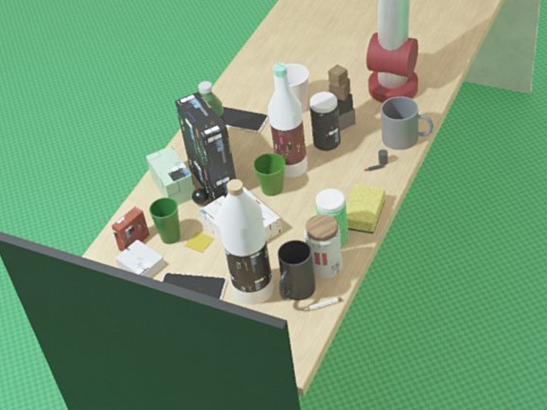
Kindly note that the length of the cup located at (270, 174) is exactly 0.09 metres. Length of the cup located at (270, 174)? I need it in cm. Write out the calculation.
Actual span ≈ 9.0 cm (from the question)
So the length is 9.0 cm.
